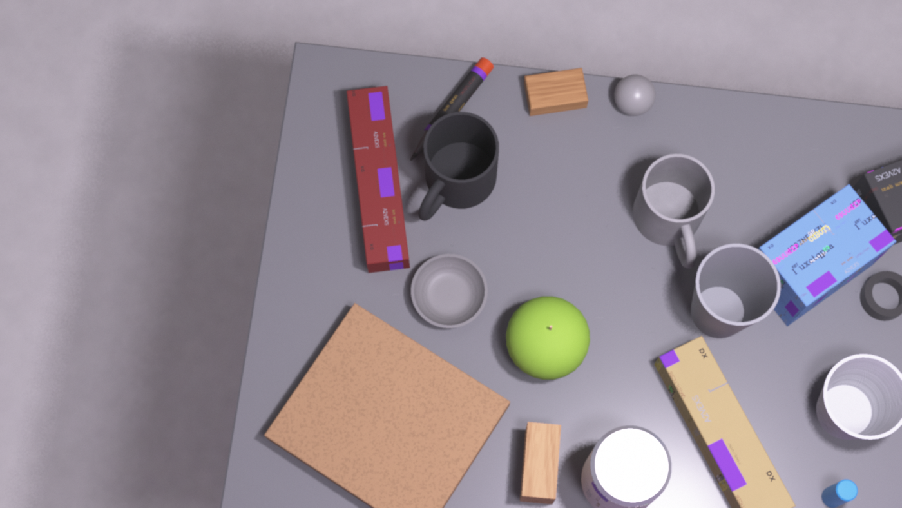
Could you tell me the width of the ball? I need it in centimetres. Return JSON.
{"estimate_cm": 4}
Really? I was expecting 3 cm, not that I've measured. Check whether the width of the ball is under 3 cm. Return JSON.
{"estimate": false}
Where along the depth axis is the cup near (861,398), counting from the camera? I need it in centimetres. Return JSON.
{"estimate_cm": 145}
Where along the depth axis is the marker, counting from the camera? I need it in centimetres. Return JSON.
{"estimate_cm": 153}
